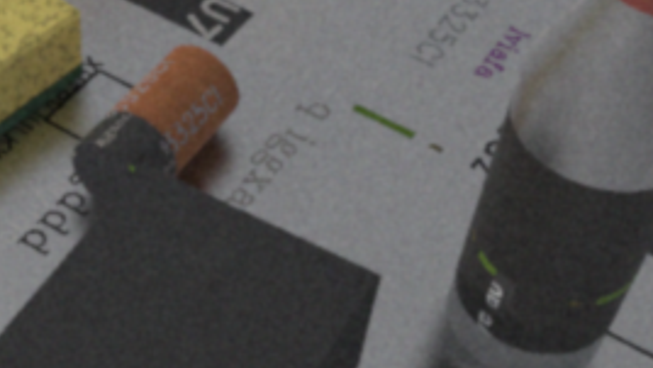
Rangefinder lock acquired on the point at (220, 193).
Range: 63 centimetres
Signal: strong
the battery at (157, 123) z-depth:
59.8 centimetres
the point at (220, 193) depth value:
63 centimetres
